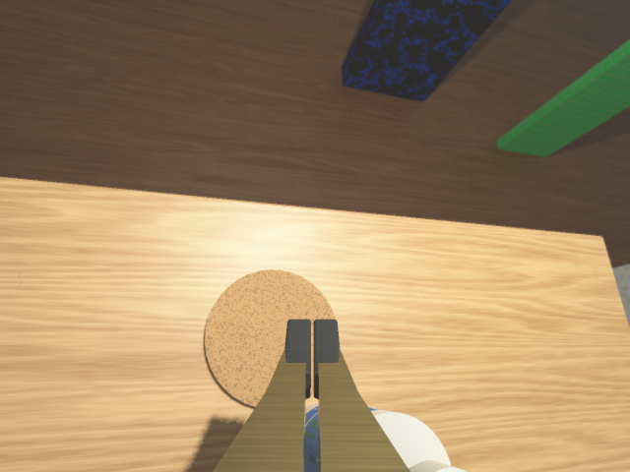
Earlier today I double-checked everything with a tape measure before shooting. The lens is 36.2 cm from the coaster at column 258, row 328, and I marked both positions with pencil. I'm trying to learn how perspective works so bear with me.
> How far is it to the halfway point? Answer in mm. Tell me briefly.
Going by the figure you gave, it's 181 mm.
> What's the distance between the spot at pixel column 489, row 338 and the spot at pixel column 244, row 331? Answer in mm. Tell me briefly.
280 mm
